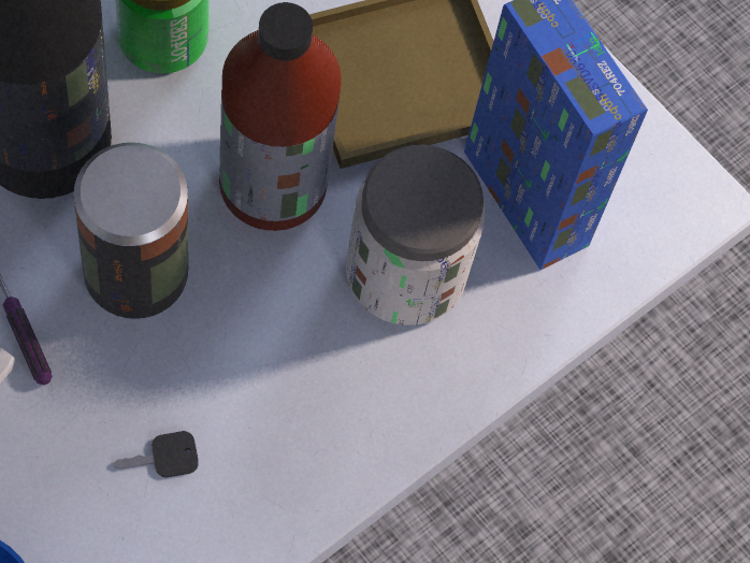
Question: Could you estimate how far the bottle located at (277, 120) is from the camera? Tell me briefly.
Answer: 1.187 m or so.

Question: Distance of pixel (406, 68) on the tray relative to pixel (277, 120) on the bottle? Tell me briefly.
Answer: Estimated: 0.203 m.

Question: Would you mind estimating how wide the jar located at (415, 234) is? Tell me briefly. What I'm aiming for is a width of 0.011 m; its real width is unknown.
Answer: roughly 0.074 m

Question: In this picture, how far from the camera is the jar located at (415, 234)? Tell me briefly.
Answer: That's 1.194 m.

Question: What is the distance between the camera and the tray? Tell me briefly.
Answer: 1.361 m or so.

